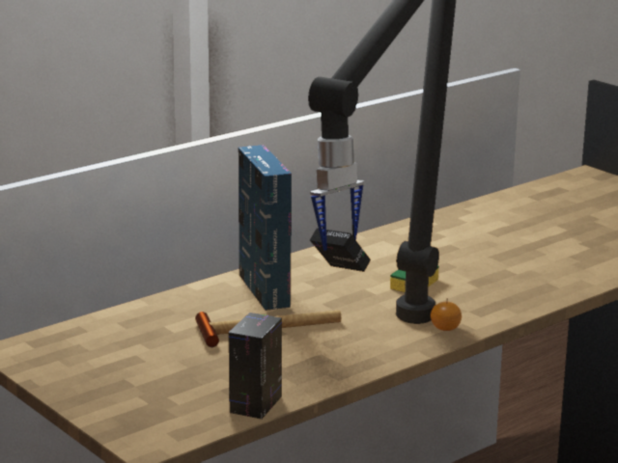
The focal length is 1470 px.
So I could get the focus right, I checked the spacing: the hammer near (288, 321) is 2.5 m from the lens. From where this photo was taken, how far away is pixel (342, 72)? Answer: Roughly 2.2 m
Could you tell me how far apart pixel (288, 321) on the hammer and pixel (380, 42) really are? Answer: Roughly 0.53 m
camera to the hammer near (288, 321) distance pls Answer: 2.5 m
